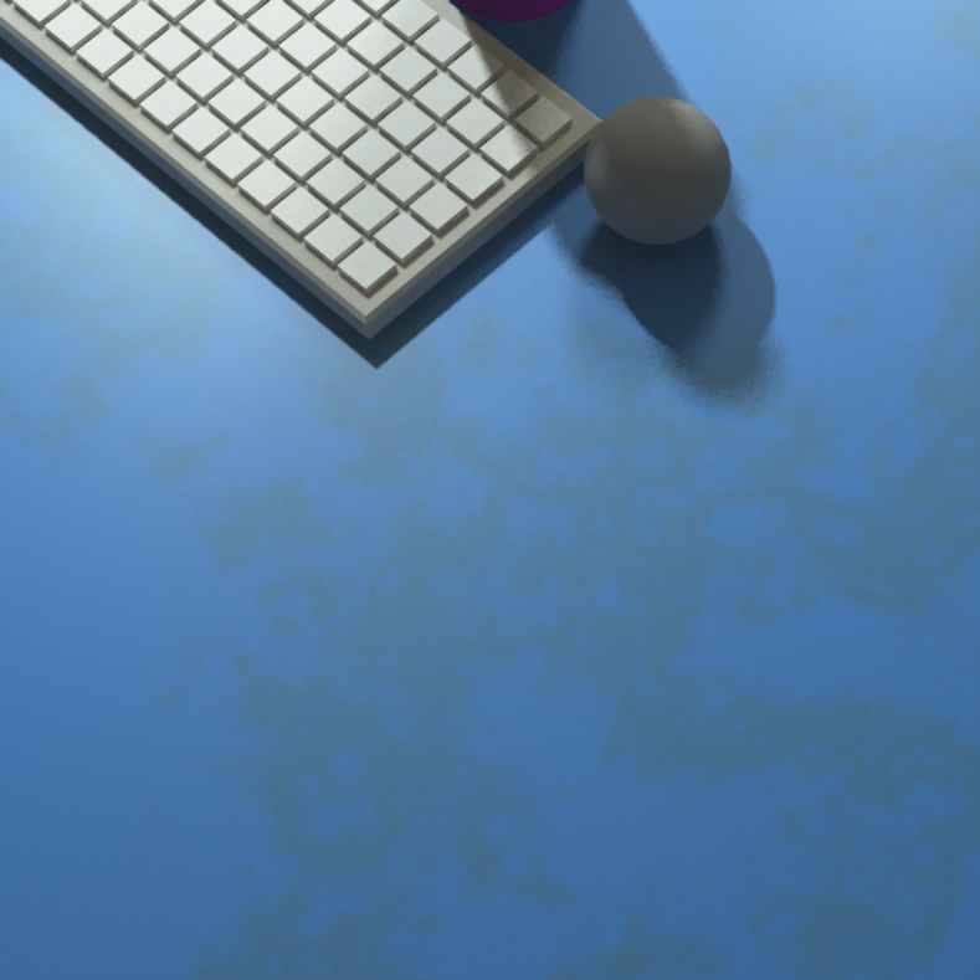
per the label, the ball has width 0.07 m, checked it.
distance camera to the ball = 2.11 m.
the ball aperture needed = 0.07 m.
